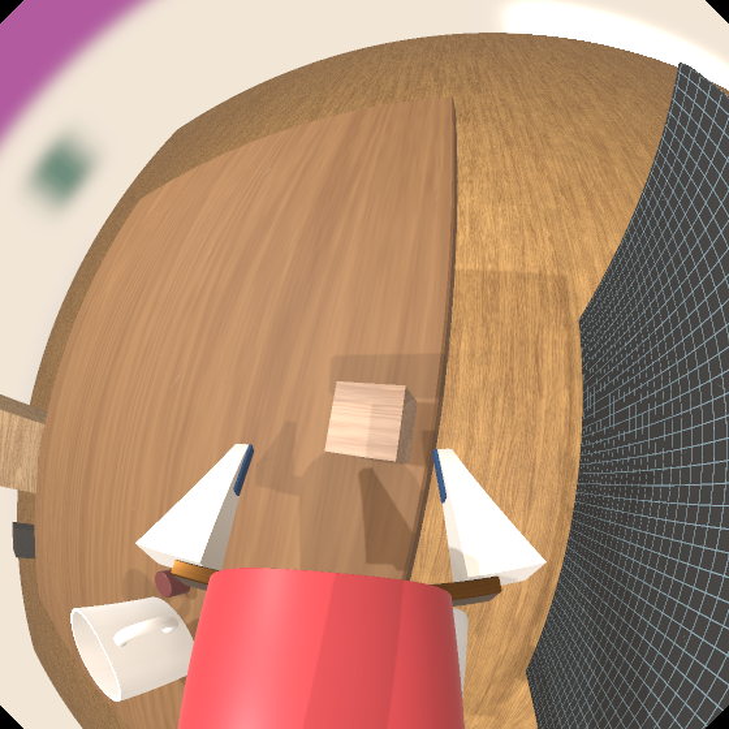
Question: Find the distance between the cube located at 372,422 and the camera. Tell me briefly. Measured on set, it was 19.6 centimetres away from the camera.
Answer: 19.6 centimetres from the camera.

